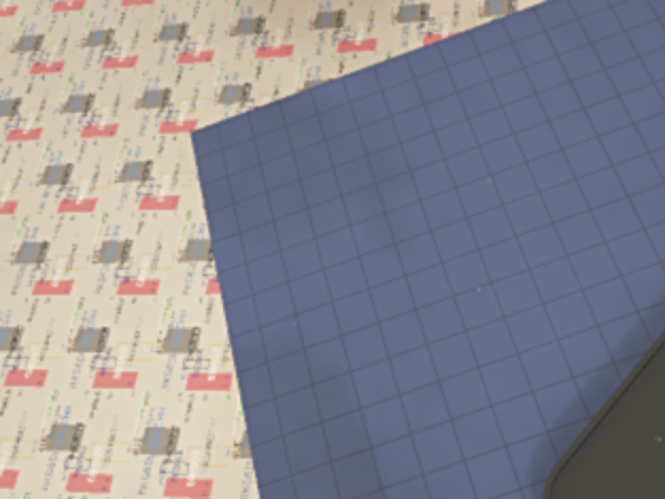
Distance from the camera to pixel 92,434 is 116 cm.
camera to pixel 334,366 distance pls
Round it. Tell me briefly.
The z-distance from the camera to pixel 334,366 is 28 cm.
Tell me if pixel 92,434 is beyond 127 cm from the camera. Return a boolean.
false
